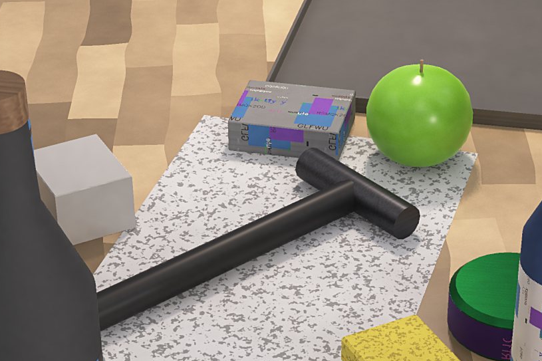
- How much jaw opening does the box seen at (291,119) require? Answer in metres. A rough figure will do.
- ~0.1 m
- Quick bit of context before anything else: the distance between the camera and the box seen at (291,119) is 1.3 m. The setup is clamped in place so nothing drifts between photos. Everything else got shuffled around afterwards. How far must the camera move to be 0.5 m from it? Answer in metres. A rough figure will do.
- 0.8 m
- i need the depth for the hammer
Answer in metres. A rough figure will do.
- ~1.17 m
